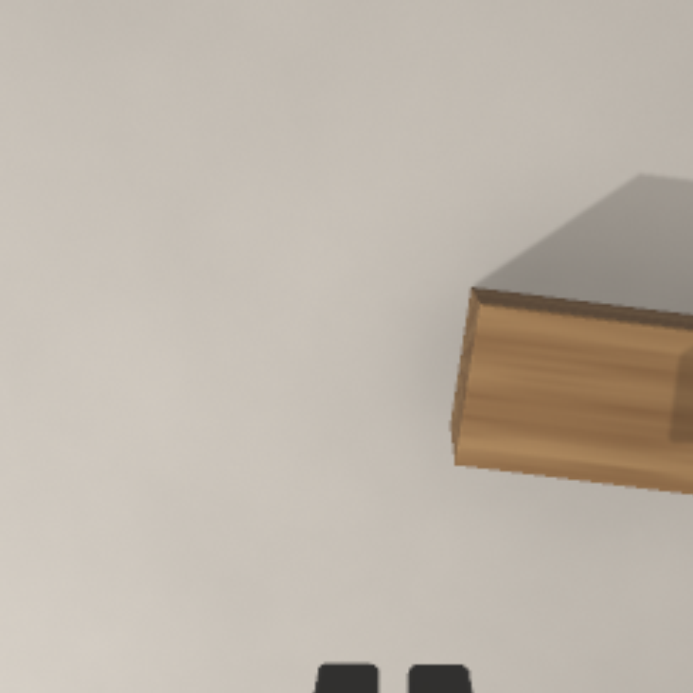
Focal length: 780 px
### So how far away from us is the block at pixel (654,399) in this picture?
167 millimeters

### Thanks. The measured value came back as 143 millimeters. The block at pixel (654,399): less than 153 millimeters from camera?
Yes

